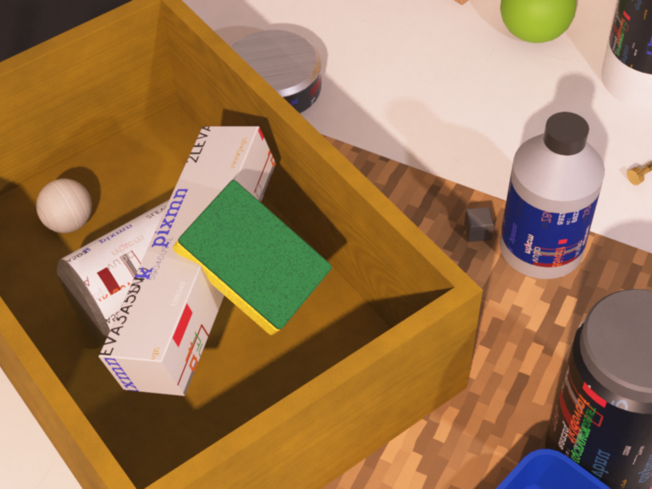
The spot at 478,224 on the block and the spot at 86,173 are 32.7 cm apart.
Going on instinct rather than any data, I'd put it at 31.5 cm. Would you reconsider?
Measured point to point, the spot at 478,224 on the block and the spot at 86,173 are 32.7 cm apart.
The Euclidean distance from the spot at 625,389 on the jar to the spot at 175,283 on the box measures 28.5 cm.
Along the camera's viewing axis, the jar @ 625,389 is 65.7 cm out.
